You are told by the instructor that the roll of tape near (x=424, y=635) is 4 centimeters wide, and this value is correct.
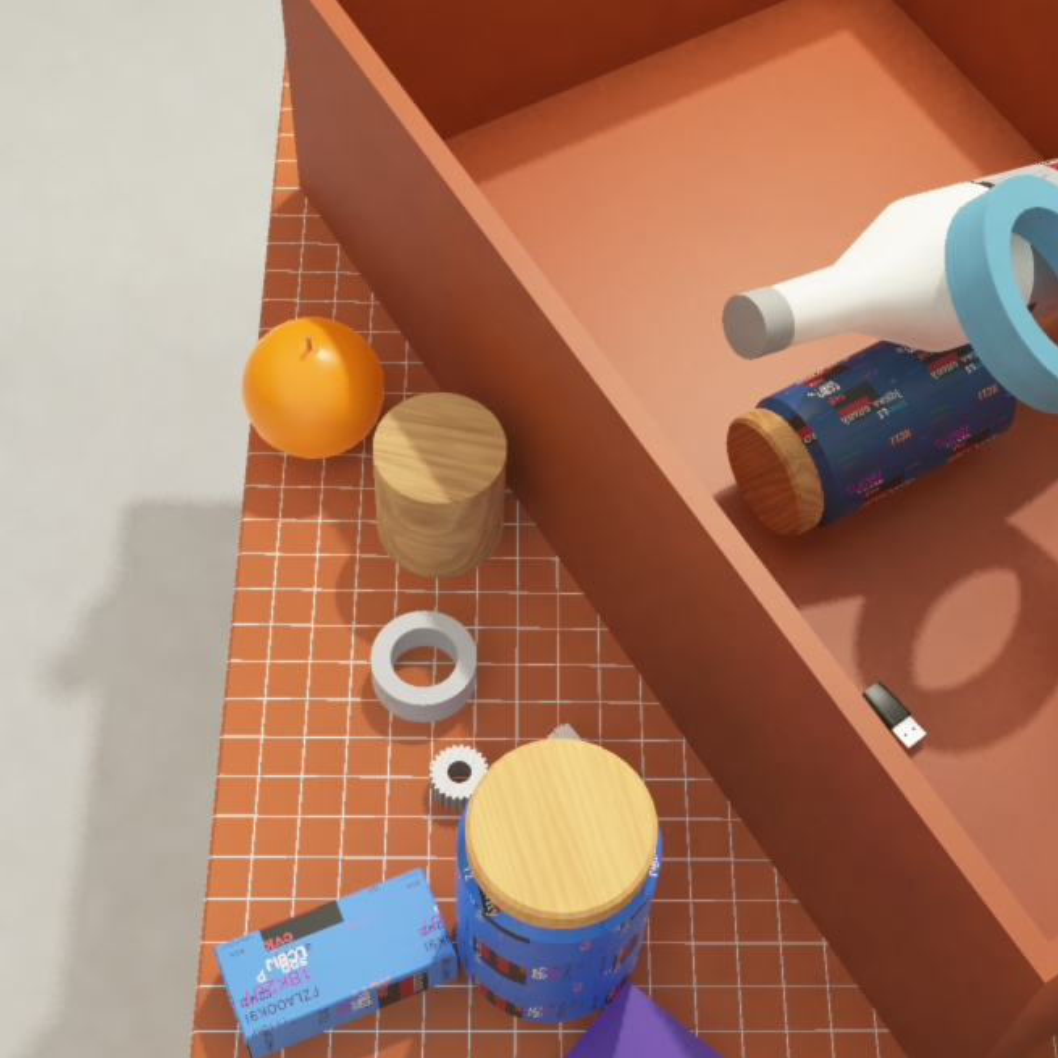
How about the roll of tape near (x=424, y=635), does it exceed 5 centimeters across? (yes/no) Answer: No
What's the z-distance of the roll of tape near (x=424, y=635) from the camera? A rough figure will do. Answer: About 77 centimeters
